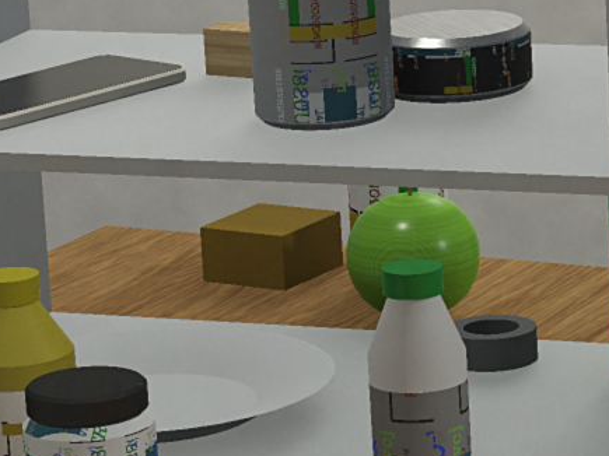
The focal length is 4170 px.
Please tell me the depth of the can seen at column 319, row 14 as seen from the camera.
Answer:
The camera is separated from the can seen at column 319, row 14 by 2.15 m.
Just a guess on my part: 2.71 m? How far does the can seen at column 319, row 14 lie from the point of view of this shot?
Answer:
The can seen at column 319, row 14 has a depth from the camera of 2.15 m.
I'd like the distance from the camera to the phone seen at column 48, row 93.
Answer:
The phone seen at column 48, row 93 has a depth from the camera of 2.26 m.
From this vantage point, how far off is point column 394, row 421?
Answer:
Point column 394, row 421 is at a depth of 2.05 m.
